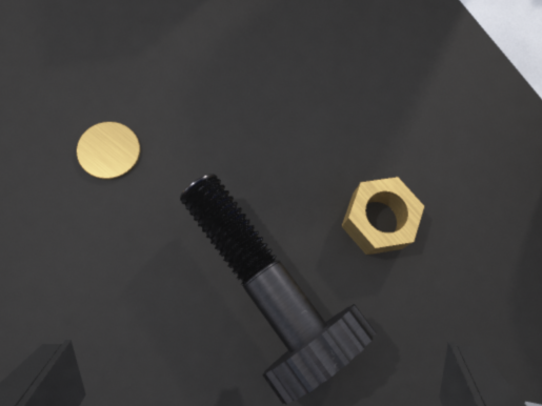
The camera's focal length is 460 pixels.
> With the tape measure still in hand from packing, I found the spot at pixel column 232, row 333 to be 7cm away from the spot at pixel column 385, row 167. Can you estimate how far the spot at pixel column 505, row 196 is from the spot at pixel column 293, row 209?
Around 6.9cm
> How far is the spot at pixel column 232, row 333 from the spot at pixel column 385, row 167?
7cm
